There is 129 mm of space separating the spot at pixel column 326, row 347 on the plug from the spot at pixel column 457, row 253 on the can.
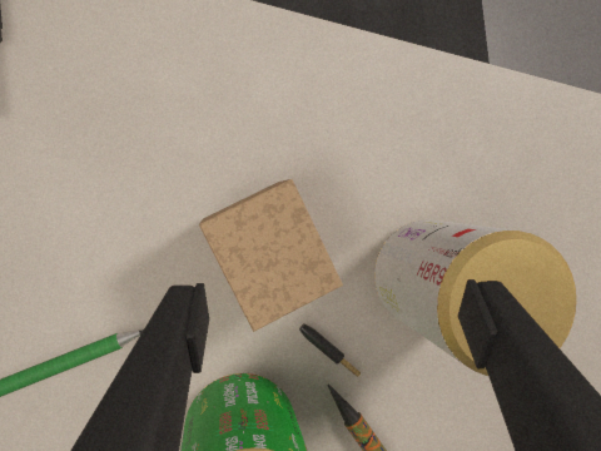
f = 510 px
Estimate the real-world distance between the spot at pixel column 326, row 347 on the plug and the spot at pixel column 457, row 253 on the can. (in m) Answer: 0.129 metres.
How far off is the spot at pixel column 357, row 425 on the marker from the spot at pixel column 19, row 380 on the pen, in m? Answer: 0.218 metres.
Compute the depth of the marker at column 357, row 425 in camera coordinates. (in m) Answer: 0.342 metres.
